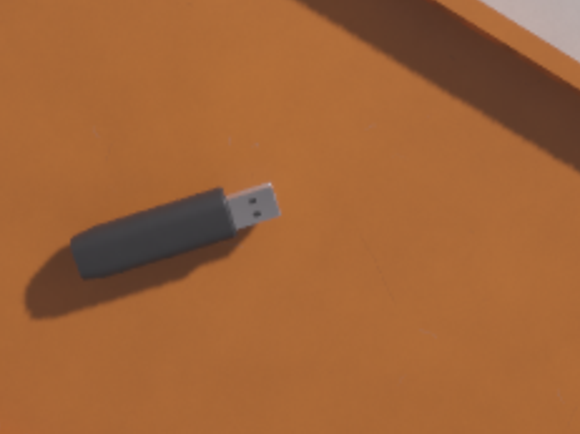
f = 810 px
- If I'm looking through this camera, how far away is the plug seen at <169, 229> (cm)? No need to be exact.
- 20 centimetres.
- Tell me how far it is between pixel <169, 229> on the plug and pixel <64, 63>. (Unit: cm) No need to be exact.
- 5 centimetres.
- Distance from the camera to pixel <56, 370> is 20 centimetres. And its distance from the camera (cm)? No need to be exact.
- 20 centimetres.
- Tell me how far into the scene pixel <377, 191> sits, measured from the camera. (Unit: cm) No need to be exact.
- 20 centimetres.
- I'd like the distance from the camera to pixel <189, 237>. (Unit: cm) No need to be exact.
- 18 centimetres.
